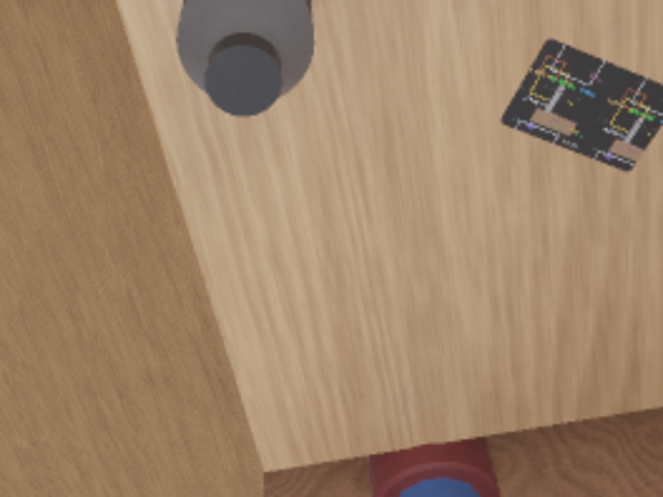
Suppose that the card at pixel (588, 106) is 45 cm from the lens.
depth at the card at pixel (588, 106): 45 cm
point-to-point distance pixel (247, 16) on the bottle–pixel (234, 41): 1.6 cm
